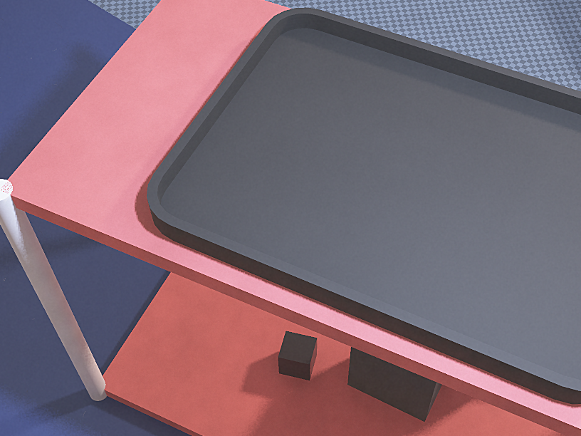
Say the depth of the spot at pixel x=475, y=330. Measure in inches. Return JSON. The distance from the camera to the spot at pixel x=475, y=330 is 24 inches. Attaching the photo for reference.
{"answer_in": 24}

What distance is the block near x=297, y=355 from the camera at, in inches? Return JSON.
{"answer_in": 38.8}

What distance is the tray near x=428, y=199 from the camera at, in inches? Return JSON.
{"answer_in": 26.8}

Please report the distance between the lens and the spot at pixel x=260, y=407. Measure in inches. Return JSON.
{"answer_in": 39.2}

